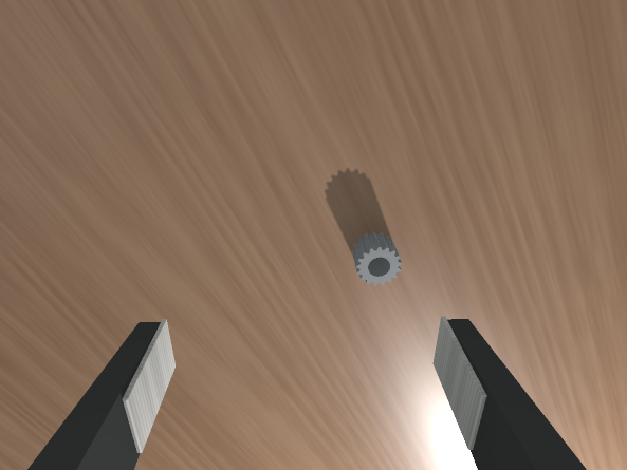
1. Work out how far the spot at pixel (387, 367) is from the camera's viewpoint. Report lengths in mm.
298
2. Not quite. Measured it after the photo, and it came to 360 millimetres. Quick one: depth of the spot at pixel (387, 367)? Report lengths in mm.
360
